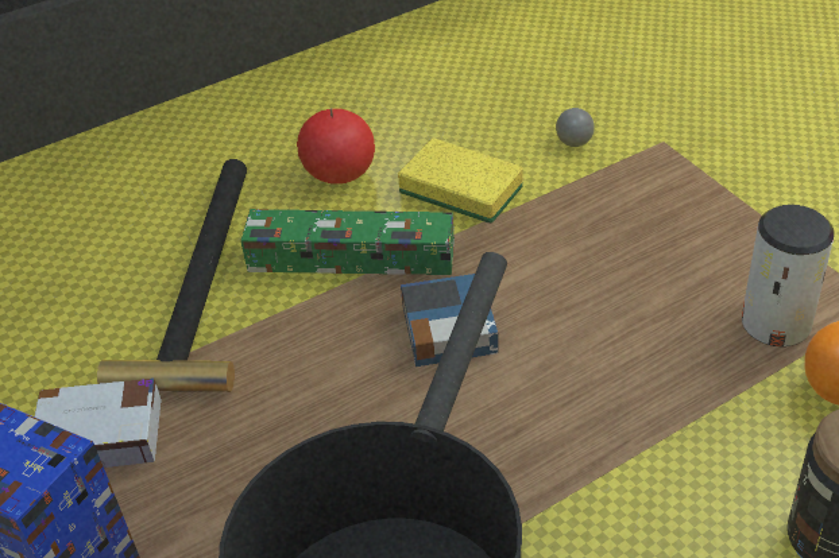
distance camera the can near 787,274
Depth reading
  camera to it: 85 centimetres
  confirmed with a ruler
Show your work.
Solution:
Depth = 85.0 cm (your figure)
Answer: 85.0 cm
